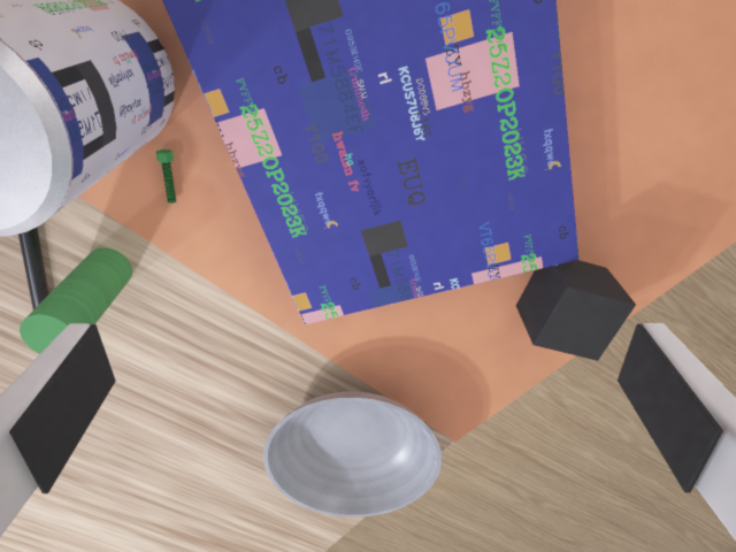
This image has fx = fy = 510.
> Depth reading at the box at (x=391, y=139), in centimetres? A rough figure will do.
25 centimeters
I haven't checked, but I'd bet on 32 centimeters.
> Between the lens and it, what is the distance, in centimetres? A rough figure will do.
25 centimeters
